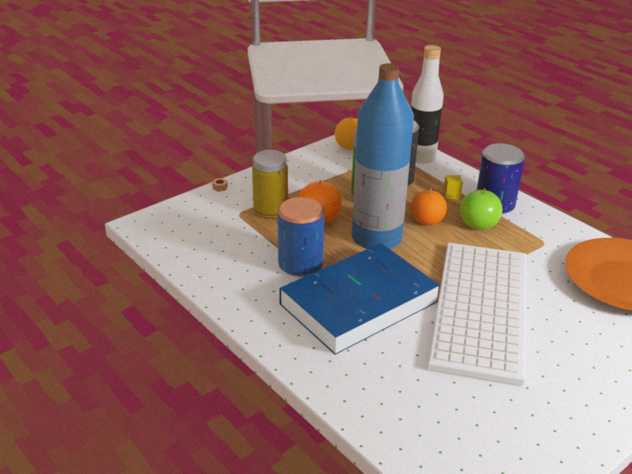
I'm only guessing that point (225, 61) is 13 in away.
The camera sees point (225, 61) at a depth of 143 in.
